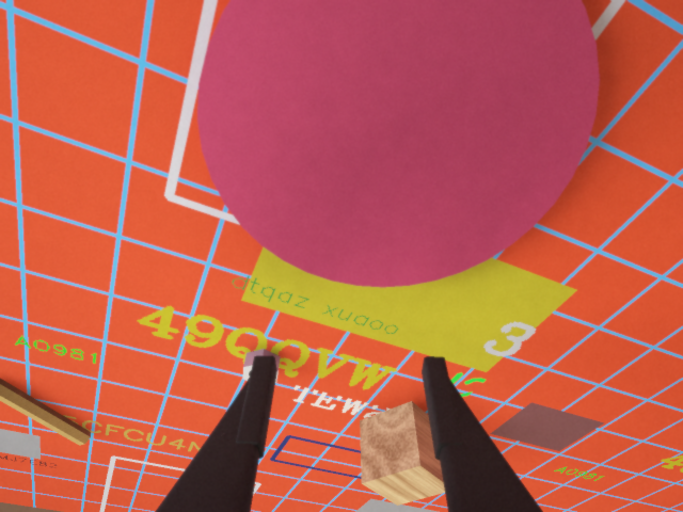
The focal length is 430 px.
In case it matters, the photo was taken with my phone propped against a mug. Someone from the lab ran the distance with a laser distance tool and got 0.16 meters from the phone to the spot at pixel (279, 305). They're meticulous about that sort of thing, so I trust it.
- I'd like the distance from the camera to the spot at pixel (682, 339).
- 0.171 meters
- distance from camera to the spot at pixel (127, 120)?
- 0.115 meters
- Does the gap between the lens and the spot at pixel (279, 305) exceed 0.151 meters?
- yes
